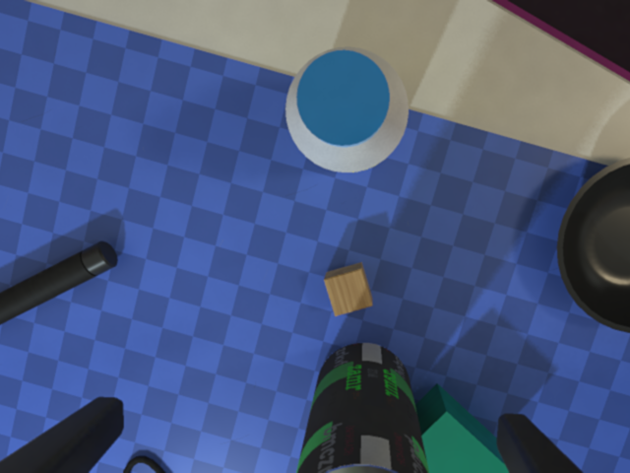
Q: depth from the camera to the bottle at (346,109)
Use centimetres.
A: approximately 17.1 cm
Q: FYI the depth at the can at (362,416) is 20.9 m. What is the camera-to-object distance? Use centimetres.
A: I think there's been a mix-up: it looks like 20.9 cm, not 20.9 m.
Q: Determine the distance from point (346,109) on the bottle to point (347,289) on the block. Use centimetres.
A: approximately 12.8 cm
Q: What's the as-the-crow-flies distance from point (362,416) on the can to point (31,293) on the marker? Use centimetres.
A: approximately 19.9 cm
